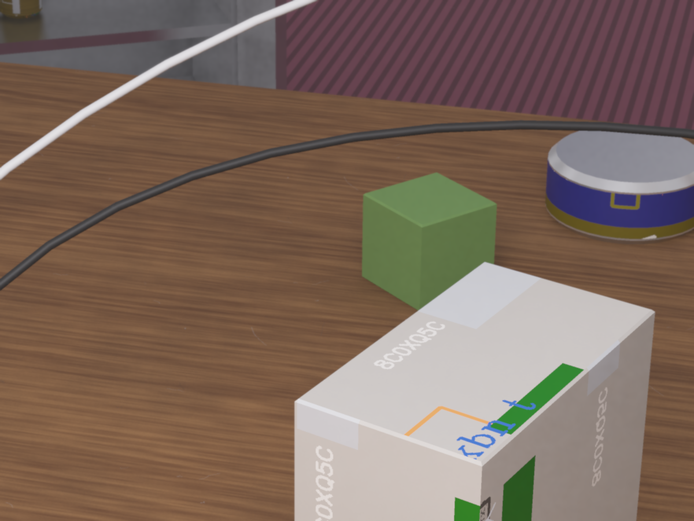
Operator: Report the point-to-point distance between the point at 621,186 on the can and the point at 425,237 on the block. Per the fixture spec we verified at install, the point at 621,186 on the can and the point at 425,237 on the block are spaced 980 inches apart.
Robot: Roughly 5.1 inches. The 980 inches figure must have the wrong number or unit.
